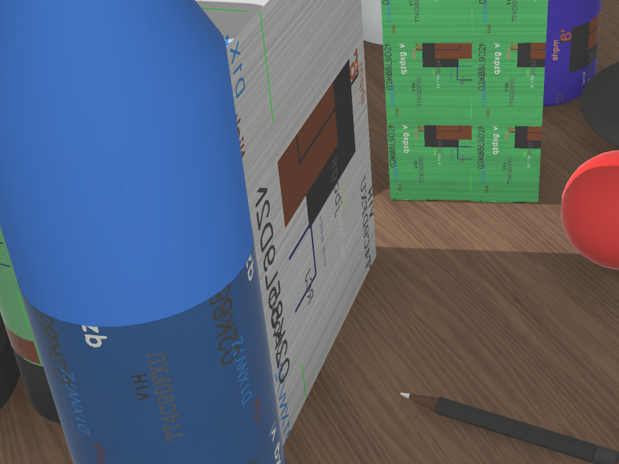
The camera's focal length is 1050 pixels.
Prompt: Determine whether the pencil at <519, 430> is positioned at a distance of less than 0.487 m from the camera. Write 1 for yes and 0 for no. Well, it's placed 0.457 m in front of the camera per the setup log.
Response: 1

